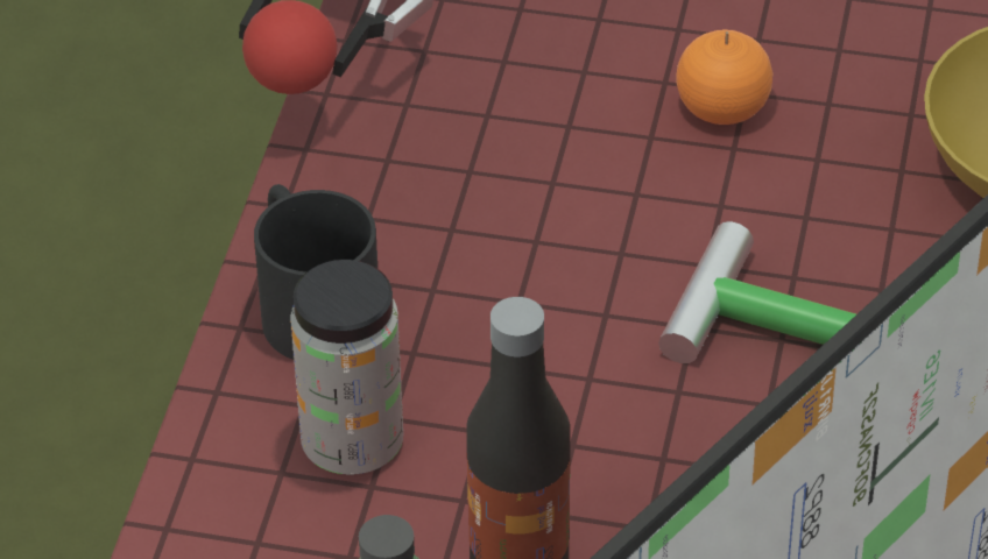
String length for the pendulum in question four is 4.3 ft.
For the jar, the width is 0.2 ft.
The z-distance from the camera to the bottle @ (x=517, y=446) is 5.8 ft.
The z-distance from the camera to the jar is 6.1 ft.
